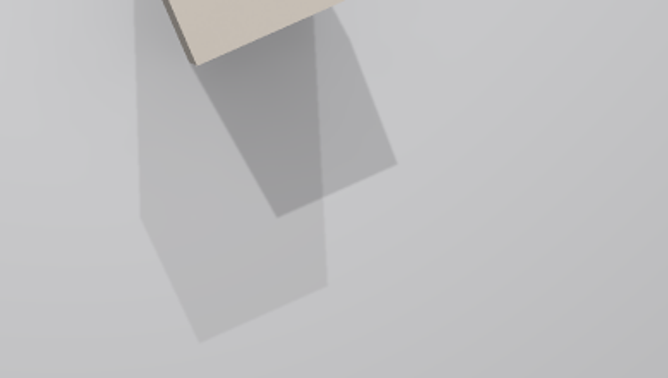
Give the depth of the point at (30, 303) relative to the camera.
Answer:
7.2 inches.
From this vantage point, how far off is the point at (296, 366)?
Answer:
7.9 inches.
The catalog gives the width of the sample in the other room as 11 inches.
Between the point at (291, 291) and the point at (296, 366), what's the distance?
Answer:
0.8 inches.
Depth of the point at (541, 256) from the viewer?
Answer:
8.2 inches.
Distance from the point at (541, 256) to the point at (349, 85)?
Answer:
2.5 inches.
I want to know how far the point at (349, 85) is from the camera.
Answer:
7.5 inches.
